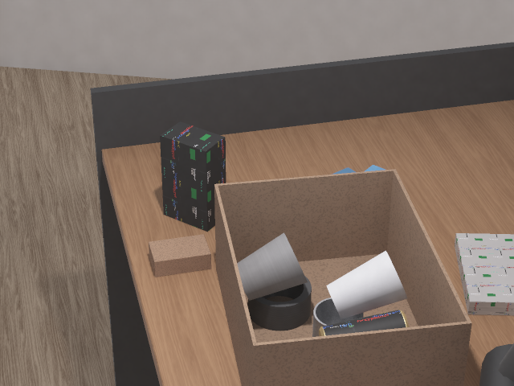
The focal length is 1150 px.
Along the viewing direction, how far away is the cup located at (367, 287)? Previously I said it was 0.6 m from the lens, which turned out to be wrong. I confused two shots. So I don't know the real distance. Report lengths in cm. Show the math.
Actual span ≈ 6.4 cm
Endpoints: (356, 267), (374, 308)
Apparent span = √((374 - 356)² + (308 - 267)²) = 45 px
Distance from the camera = focal length × actual span / apparent span = 1150 × 6.4 / 45 = 163.6 cm
